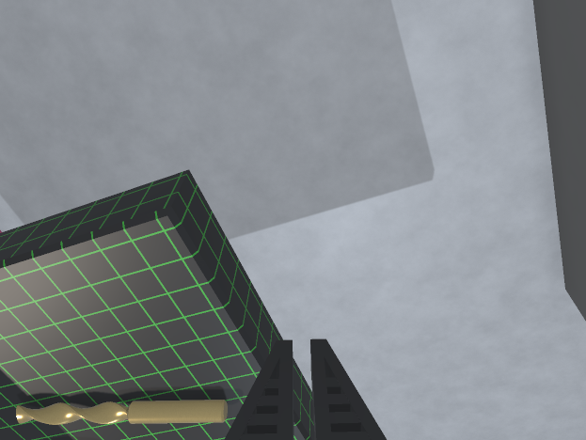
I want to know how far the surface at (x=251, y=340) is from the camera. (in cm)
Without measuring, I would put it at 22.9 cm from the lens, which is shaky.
approx. 19.4 cm
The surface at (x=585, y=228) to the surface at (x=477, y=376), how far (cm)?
approx. 51.9 cm
